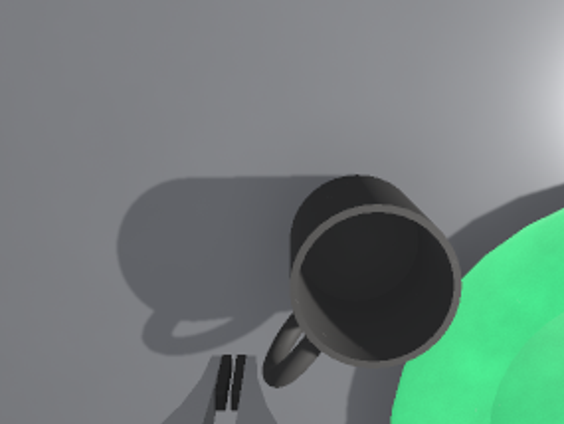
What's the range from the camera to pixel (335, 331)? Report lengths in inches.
roughly 11.4 inches
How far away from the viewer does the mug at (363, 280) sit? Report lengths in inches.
roughly 13.3 inches
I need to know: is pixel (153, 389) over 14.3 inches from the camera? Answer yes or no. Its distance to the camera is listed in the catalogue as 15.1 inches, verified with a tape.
yes
